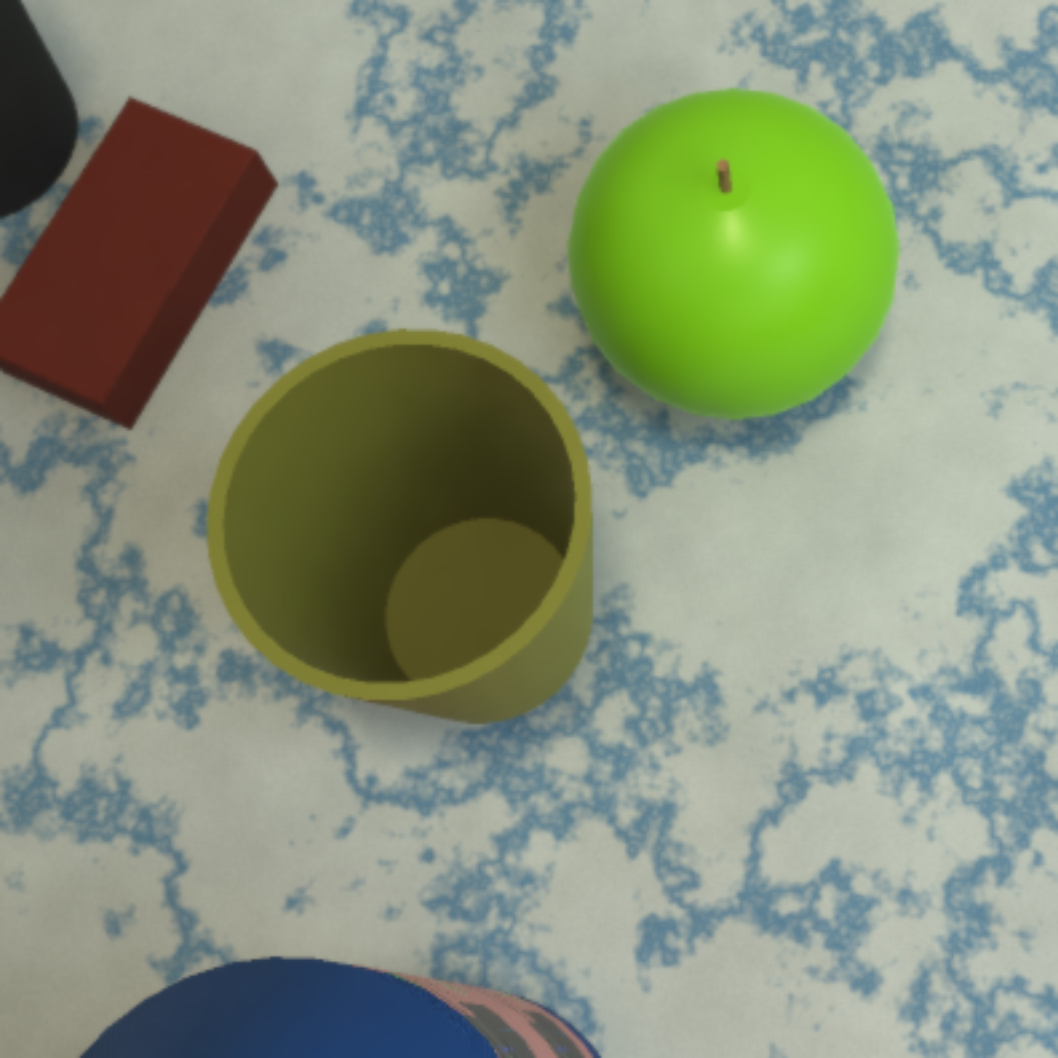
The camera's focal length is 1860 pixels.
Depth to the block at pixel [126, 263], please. ~42 centimetres
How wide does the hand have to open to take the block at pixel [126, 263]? ~3.9 centimetres
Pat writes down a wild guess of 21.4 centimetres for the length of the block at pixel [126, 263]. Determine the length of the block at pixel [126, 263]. ~7 centimetres
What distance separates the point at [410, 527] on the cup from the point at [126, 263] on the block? ~9.1 centimetres
